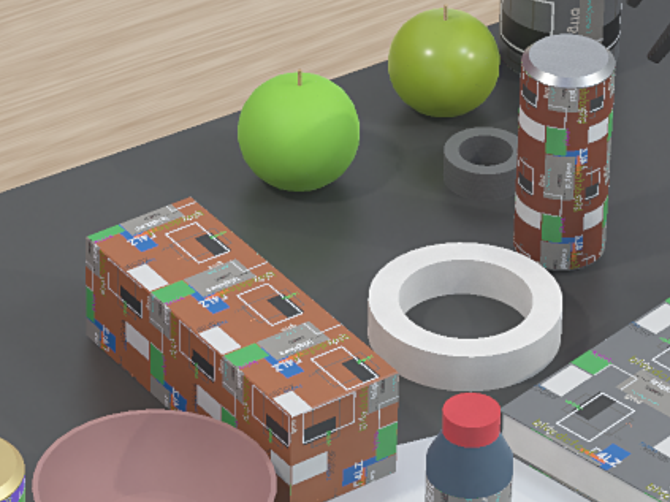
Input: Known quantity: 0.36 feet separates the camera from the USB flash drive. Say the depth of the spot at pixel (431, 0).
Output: 14.3 feet.
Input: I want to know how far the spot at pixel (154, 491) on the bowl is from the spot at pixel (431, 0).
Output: 5.6 feet.
